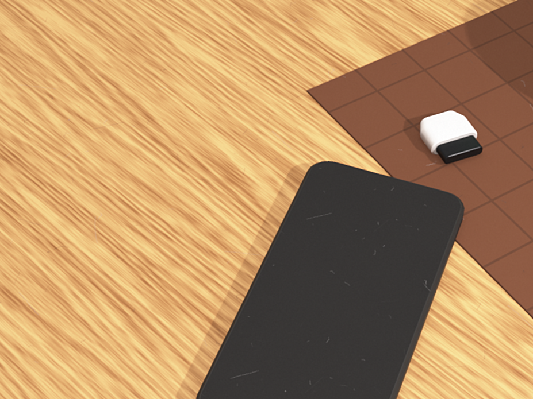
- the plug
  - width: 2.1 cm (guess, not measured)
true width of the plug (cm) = 2.5
